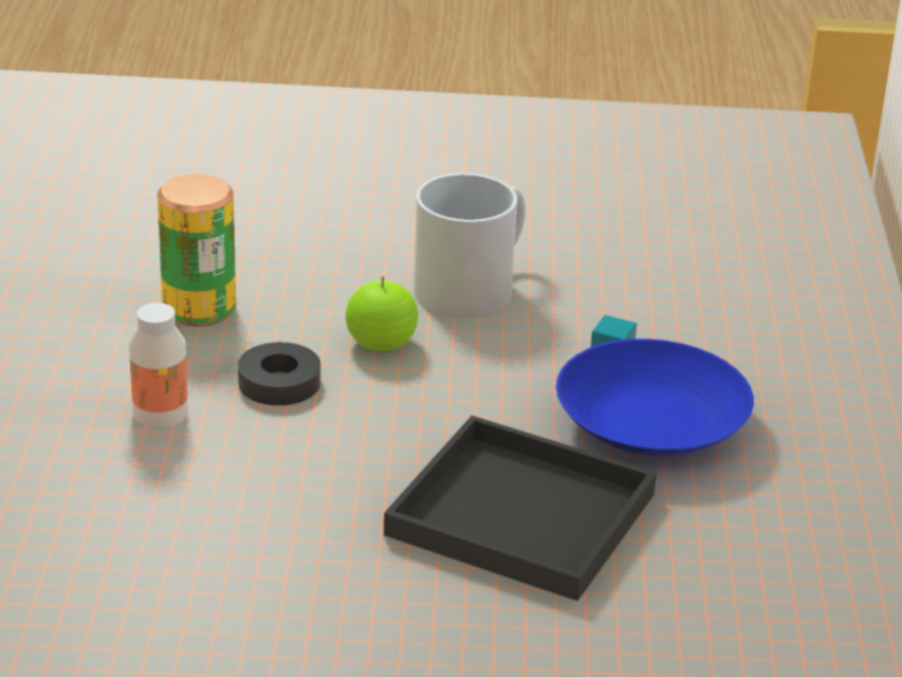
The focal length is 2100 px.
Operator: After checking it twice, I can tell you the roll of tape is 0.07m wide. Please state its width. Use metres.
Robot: 0.07m
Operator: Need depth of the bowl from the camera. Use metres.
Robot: About 1.85m
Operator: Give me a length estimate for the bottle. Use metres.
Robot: About 0.11m
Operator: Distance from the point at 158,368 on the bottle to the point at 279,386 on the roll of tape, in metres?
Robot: About 0.11m
